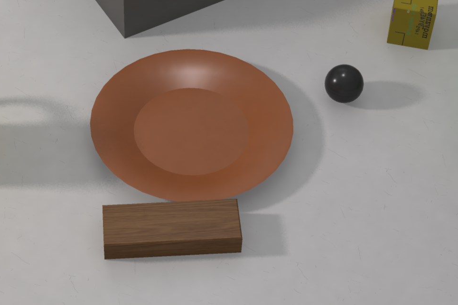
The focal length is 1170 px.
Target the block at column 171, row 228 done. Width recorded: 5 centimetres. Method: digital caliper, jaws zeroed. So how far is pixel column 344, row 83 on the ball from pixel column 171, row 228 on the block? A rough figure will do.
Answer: 25 centimetres.
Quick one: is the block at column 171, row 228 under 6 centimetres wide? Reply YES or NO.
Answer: YES.
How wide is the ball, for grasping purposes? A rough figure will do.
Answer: 4 centimetres.
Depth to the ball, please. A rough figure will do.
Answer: 118 centimetres.
